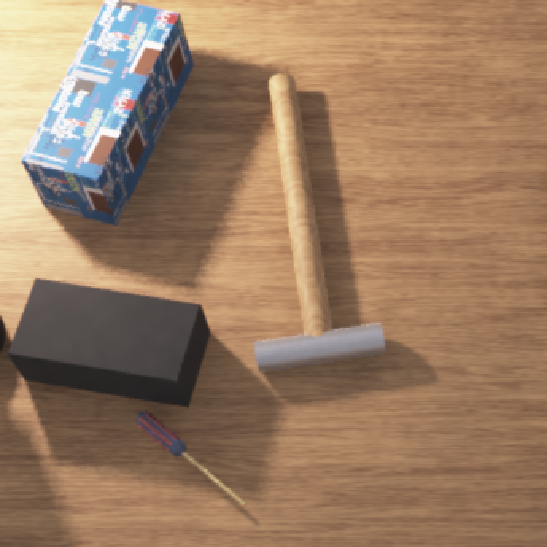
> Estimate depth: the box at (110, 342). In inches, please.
45 inches
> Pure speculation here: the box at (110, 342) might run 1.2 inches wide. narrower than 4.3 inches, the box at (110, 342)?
yes
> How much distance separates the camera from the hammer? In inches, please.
47.6 inches
